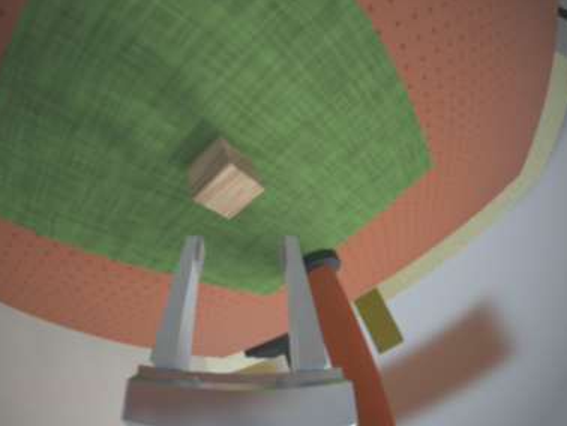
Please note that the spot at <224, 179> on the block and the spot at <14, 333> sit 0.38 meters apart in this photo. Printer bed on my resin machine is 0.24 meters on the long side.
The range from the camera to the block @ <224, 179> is 0.133 meters.
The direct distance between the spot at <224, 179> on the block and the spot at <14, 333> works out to 0.38 meters.
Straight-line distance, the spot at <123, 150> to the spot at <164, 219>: 0.064 meters.
